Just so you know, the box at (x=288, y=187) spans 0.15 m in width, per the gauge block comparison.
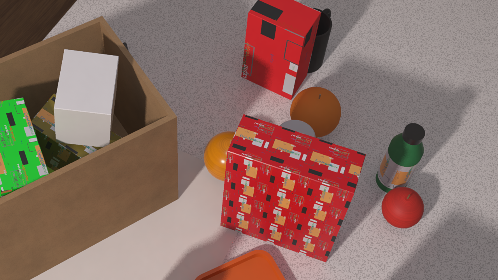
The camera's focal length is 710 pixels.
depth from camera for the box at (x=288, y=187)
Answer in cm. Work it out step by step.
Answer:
True size ≈ 15.0 cm (given)
Opposite edges: (225, 168), (347, 208)
Size in pixels = √((347 − 225)² + (208 − 168)²) = 128 px
Distance = focal length × true size ÷ size in pixels = 710 × 15.0 ÷ 128 = 83.2 cm
